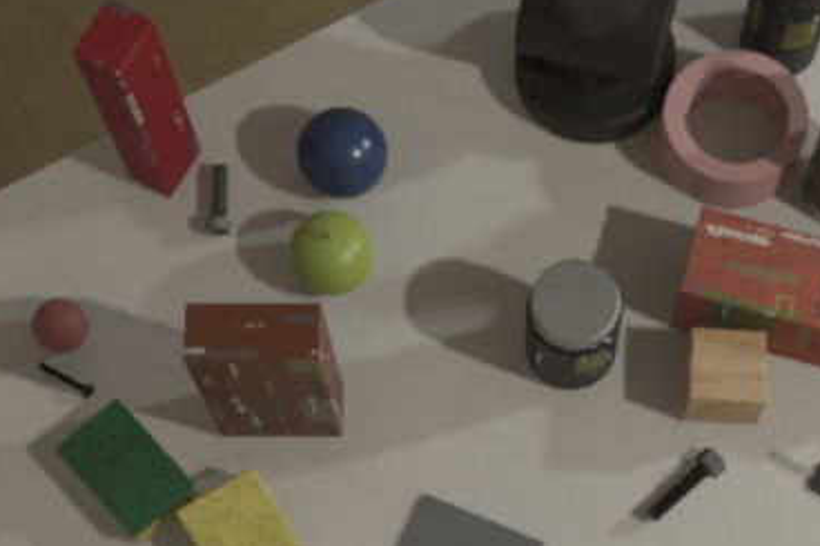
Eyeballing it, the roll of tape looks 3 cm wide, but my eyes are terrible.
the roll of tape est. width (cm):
10
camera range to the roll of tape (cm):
139
